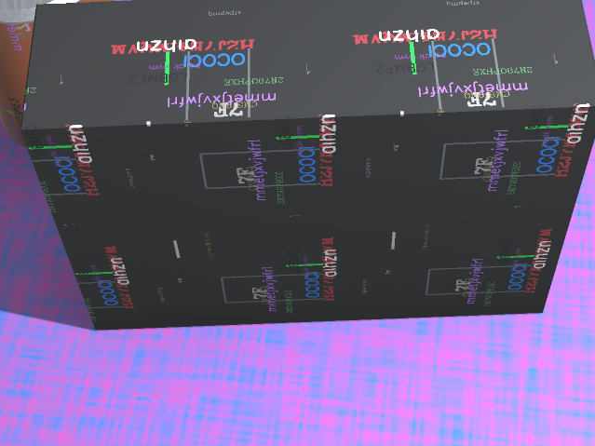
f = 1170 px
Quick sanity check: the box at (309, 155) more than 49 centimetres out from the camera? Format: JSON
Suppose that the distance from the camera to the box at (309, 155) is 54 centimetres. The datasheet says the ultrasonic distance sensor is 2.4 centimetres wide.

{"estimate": true}

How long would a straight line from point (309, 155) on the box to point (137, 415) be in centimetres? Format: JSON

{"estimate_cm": 20}

